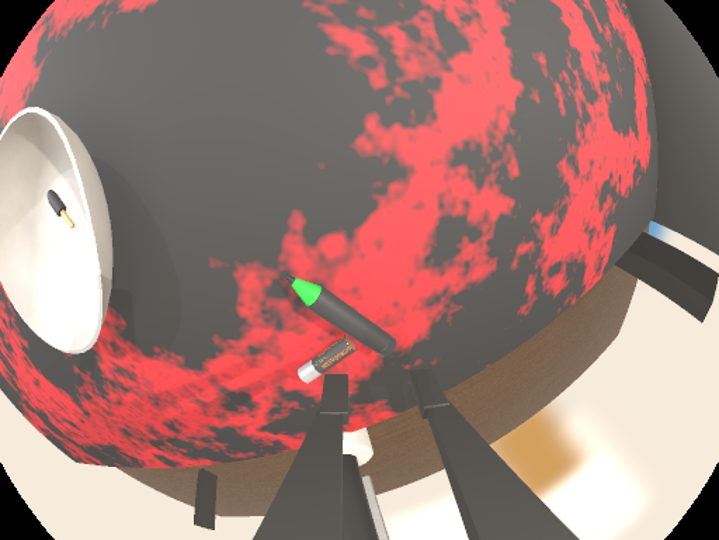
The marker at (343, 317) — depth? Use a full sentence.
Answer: Along the camera's viewing axis, the marker at (343, 317) is 16.3 cm out.
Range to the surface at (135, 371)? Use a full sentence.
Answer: The range from the camera to the surface at (135, 371) is 16.4 cm.
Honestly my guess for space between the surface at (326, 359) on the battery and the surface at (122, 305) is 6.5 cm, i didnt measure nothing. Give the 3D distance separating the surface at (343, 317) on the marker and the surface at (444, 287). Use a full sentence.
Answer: As the crow flies, the surface at (343, 317) on the marker to the surface at (444, 287) is 8.6 cm.
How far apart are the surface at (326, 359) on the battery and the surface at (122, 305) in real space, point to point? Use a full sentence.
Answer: The distance from the surface at (326, 359) on the battery to the surface at (122, 305) is 17.4 cm.
